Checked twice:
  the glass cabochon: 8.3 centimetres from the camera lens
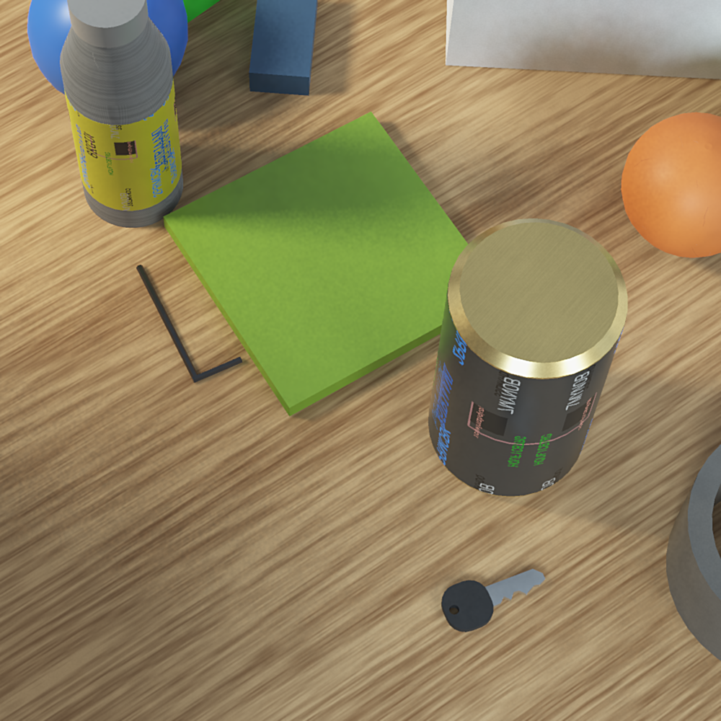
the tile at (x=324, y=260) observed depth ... 83.1 centimetres
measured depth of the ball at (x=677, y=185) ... 79.9 centimetres
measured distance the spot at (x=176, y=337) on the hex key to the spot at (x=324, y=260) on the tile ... 7.2 centimetres
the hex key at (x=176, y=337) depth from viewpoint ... 81.9 centimetres
